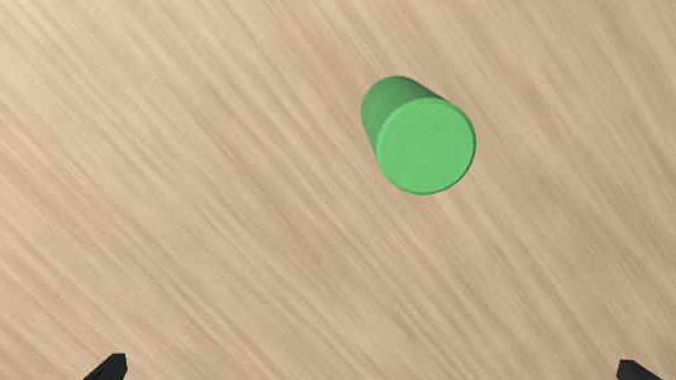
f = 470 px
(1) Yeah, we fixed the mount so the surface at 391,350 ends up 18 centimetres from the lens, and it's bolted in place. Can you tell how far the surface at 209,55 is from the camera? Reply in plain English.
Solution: The surface at 209,55 sits 14.3 centimetres from the camera.
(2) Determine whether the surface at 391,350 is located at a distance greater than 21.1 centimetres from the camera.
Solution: No.
